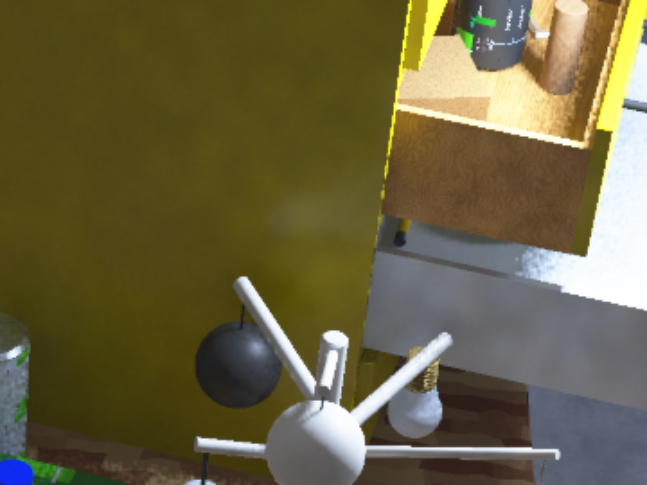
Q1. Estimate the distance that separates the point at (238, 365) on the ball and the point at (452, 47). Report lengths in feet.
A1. 1.1

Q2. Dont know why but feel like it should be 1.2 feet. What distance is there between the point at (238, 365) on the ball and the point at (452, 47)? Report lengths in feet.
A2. 1.1

